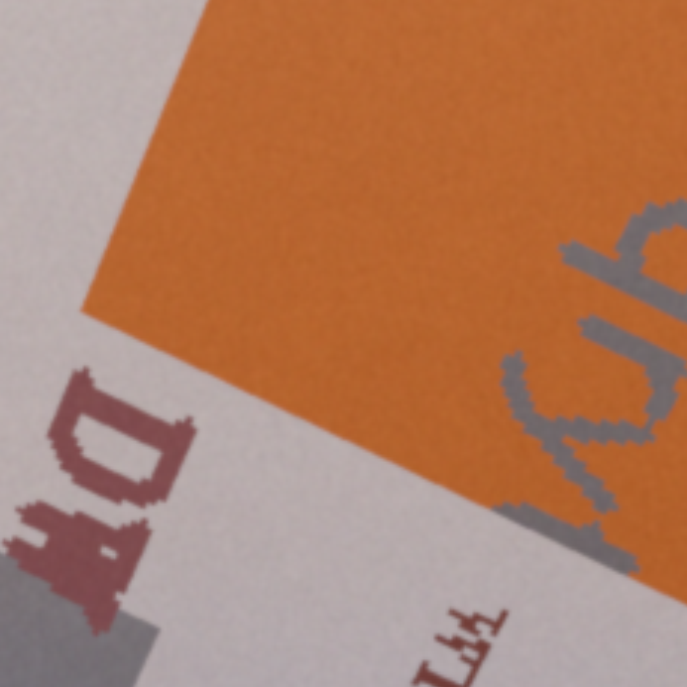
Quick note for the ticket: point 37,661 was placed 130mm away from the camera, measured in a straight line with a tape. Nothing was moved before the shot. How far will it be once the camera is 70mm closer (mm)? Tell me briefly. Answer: It works out to 60mm.
